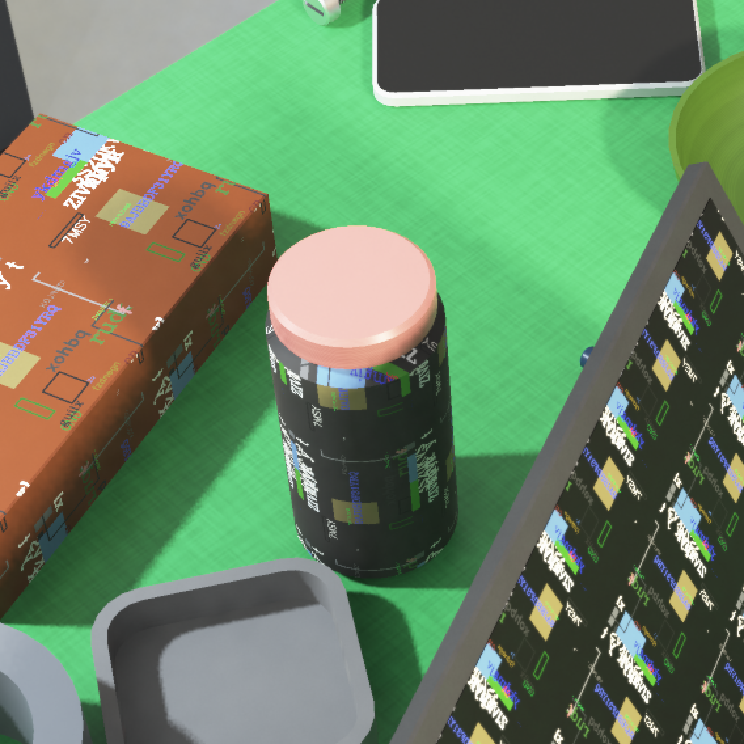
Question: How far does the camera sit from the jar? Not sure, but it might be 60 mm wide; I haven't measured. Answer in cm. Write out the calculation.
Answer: True span ≈ 6.2 cm
Opposite edges: (278, 411), (450, 392)
Span in the image = sqrt((450 - 278)^2 + (411 - 392)^2) = 173 px
Focal length ≈ 2360 px
Depth = focal length * true span / span in the image = 2360 * 6.2 / 173 = 84.6 cm
